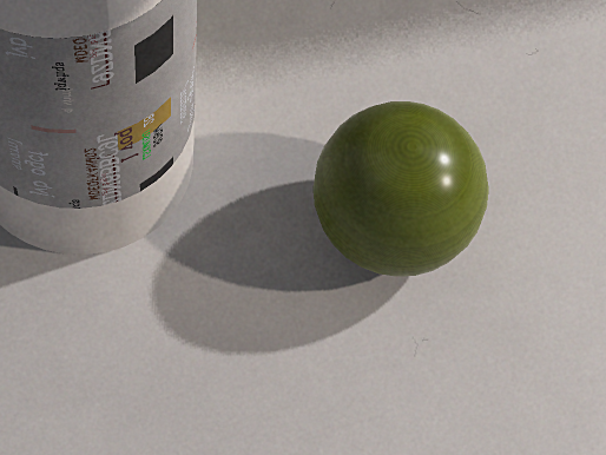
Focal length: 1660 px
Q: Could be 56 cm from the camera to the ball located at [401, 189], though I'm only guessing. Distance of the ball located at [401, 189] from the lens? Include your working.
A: Real span: about 6.4 cm
Endpoints: (338, 250), (461, 127)
Apparent span = sqrt((461 - 338)^2 + (250 - 127)^2) = 174 px
Distance from the camera = focal length * real span / apparent span = 1660 * 6.4 / 174 = 61.1 cm
